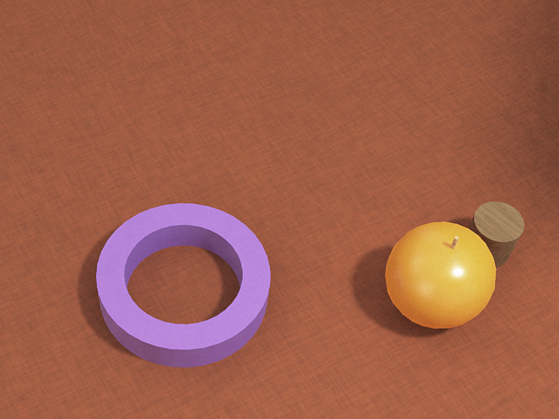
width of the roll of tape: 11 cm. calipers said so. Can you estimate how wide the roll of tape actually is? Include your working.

Real span = 11.0 cm (as stated)
Answer: 11.0 cm
